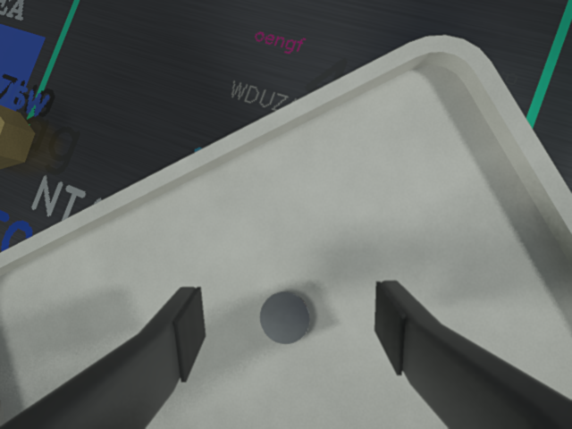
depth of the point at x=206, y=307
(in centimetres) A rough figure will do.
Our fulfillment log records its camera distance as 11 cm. 11 cm
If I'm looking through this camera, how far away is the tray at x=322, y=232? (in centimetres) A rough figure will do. about 11 cm
